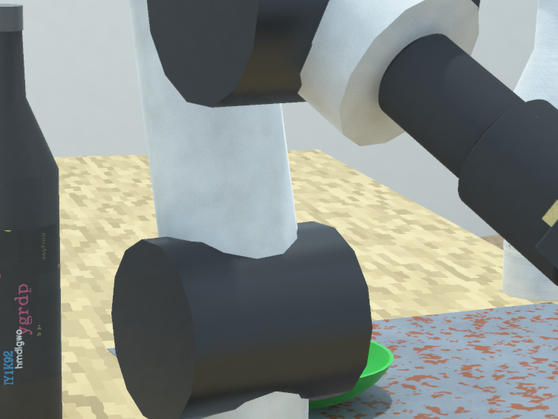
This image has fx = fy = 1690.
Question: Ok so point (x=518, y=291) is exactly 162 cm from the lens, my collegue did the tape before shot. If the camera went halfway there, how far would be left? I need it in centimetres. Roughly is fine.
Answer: 81 cm

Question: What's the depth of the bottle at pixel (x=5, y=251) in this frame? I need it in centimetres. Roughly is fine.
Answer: approximately 117 cm

